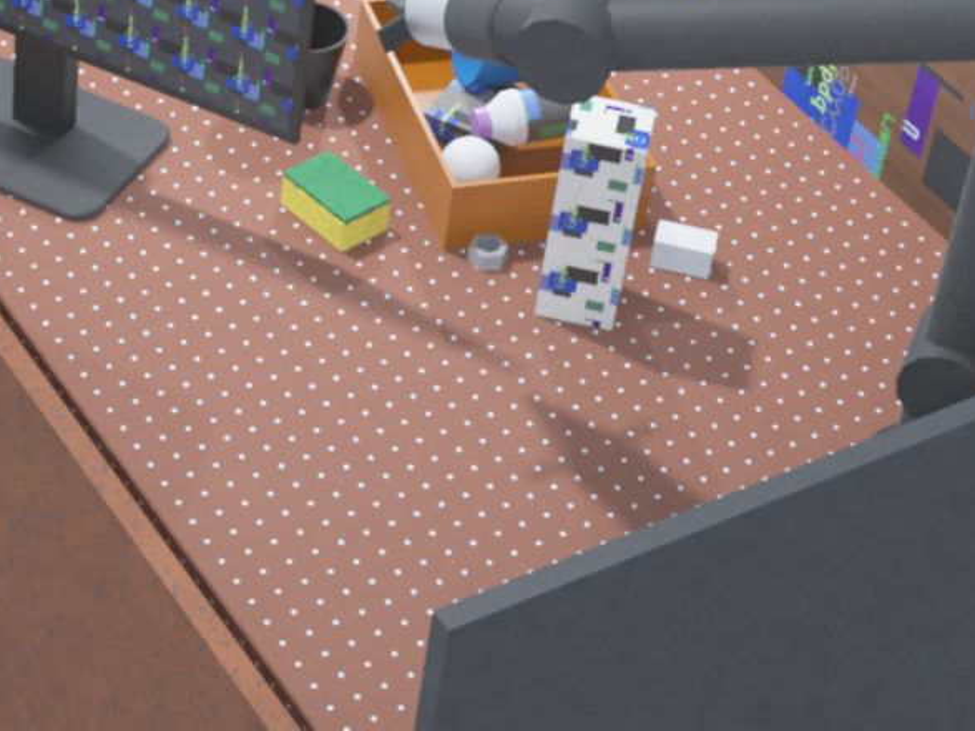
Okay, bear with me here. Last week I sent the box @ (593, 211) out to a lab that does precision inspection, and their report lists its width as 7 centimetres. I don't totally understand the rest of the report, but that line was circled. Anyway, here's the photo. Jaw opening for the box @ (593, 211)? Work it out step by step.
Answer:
Actual span = 7.0 cm (as stated)
So the width is 7.0 cm.
